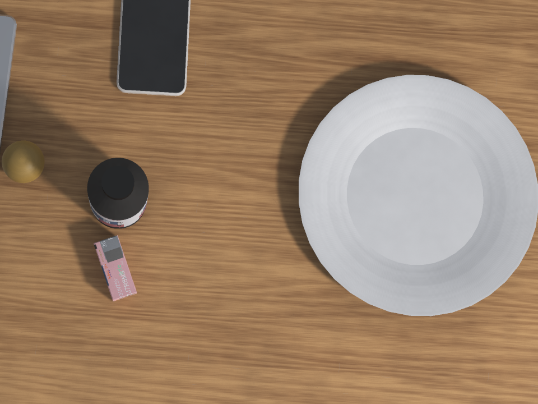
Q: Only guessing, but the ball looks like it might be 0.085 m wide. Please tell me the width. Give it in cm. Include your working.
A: Depth ≈ 115.4 cm
Endpoints: (8, 146), (37, 176)
Apparent span = √((37 - 8)² + (176 - 146)²) = 42 px
Focal length ≈ 1160 px
Actual span = depth · apparent span / focal length = 115.4 · 42 / 1160 = 4.2 cm
